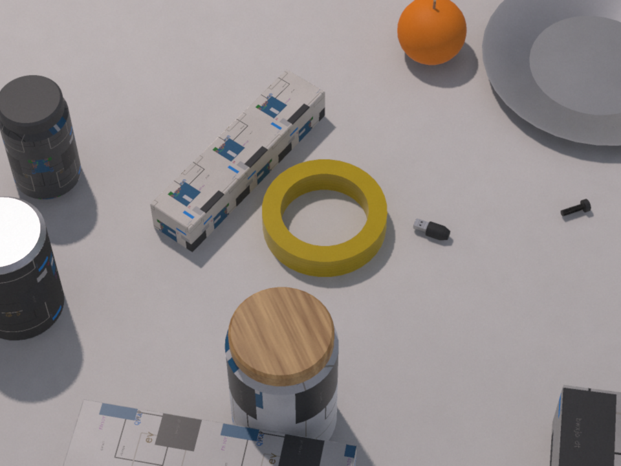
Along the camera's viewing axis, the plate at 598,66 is 54 inches out.
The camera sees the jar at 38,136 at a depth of 48 inches.
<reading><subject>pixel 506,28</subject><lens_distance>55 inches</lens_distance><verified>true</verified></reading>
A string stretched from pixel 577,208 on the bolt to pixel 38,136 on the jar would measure 19 inches.
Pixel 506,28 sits 55 inches from the camera.
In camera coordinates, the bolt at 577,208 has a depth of 51 inches.
